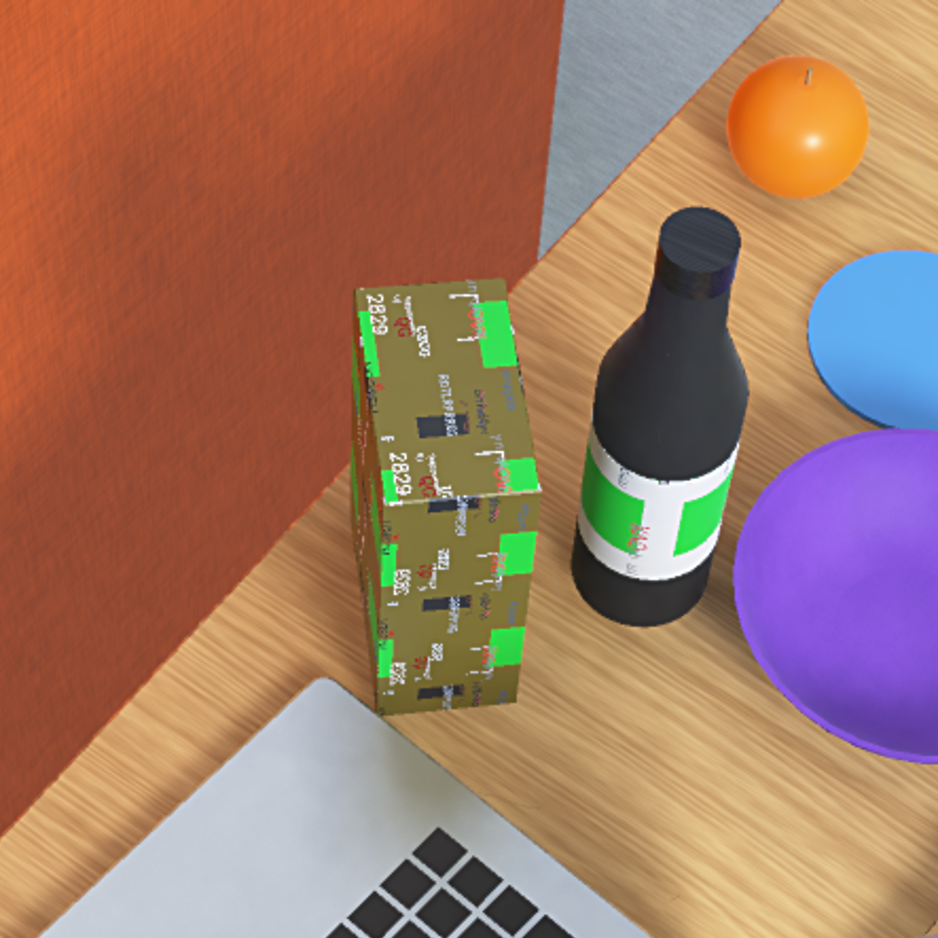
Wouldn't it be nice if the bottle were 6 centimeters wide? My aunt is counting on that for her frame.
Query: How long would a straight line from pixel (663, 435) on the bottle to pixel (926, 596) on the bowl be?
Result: around 19.1 centimeters
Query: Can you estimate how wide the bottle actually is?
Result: around 5.8 centimeters
